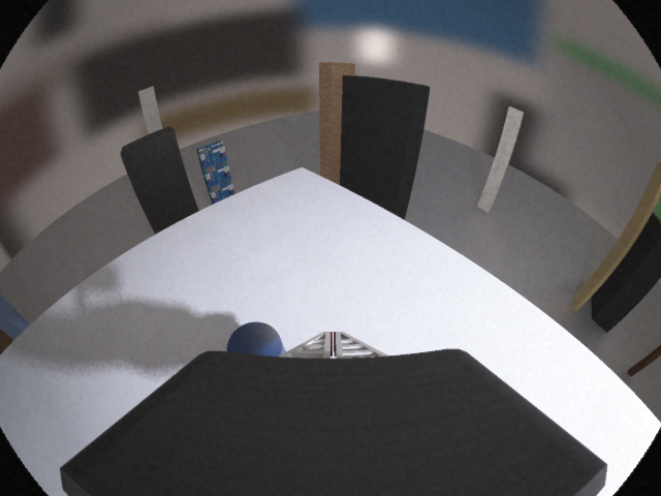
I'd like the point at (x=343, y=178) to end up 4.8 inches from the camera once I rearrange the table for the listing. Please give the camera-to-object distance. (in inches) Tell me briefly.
Roughly 60.7 inches.

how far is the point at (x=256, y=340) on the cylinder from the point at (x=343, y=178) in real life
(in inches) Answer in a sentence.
My estimate is 58.7 inches.

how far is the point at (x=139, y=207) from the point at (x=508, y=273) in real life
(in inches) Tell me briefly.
About 139.7 inches, straight-line.

